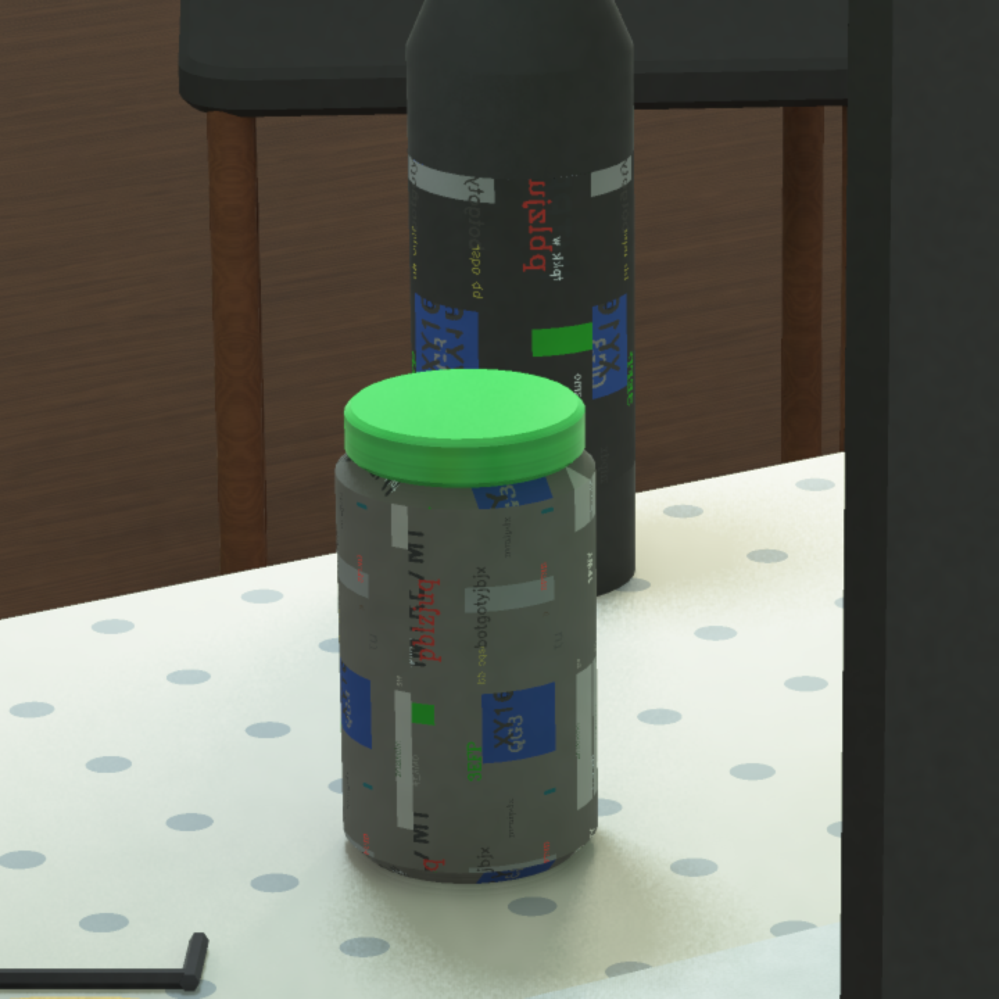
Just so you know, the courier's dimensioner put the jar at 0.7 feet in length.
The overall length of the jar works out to 0.7 feet.
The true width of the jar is 0.3 feet.
